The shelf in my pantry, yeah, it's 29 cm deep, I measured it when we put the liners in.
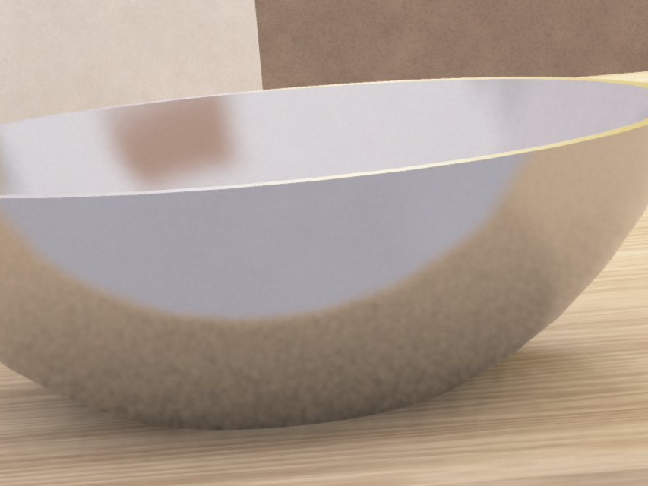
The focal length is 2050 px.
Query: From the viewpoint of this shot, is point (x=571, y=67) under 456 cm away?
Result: yes
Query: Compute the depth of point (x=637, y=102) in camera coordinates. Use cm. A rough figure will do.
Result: The distance from the camera to point (x=637, y=102) is 37 cm.
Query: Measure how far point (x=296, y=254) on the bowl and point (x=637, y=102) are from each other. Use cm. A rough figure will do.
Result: Point (x=296, y=254) on the bowl and point (x=637, y=102) are 10 cm apart.
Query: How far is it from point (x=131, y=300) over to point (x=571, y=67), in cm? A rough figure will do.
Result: The direct distance between point (x=131, y=300) and point (x=571, y=67) works out to 299 cm.
